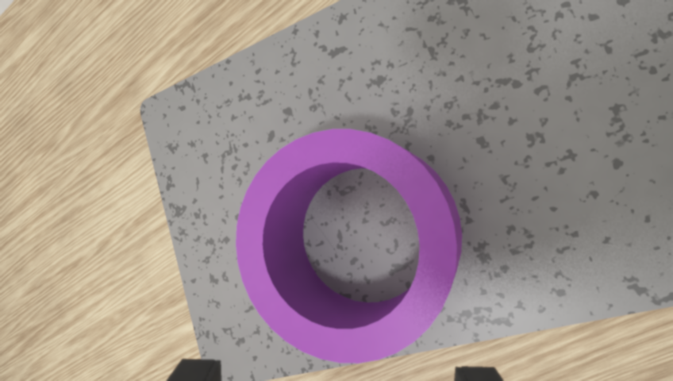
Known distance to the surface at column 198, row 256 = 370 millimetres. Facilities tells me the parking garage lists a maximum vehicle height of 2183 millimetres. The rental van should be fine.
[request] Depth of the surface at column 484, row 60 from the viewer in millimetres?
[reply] About 287 millimetres.
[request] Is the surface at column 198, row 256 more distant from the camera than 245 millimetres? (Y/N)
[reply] Y.
